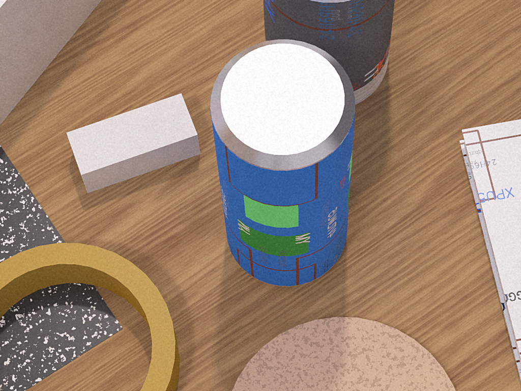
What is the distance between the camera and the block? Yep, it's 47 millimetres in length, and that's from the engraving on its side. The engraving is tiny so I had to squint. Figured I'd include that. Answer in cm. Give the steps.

Actual size = 4.7 cm, as given
Opposite edges: (77, 162), (192, 122)
Apparent size = sqrt((192 - 77)^2 + (162 - 122)^2) = 122 px
Focal length: about 1550 px
Depth = focal length * actual size / apparent size = 1550 * 4.7 / 122 = 59.7 cm
